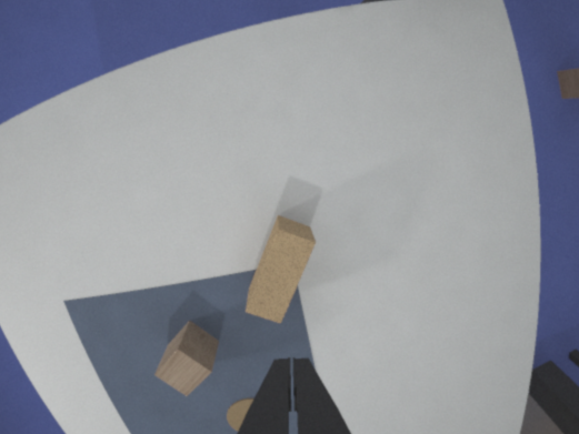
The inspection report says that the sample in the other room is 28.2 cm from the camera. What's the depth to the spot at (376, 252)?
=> That's 48 cm.
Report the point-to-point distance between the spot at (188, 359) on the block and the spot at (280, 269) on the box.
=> Just about 17 cm.
